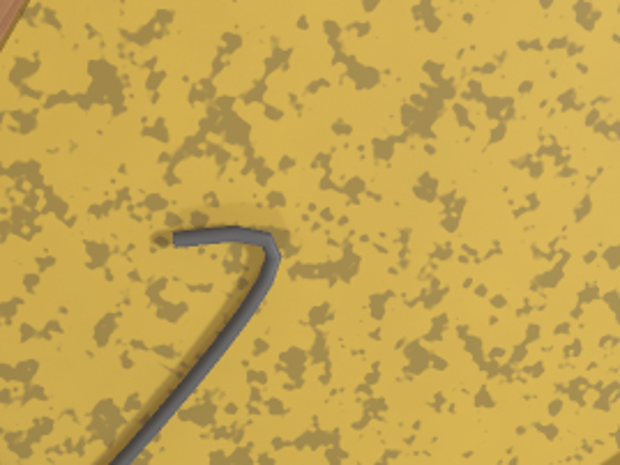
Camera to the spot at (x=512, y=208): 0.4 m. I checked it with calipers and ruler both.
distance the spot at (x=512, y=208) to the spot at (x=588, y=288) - 0.05 m
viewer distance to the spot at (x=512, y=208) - 0.4 m
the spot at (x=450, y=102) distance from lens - 0.38 m
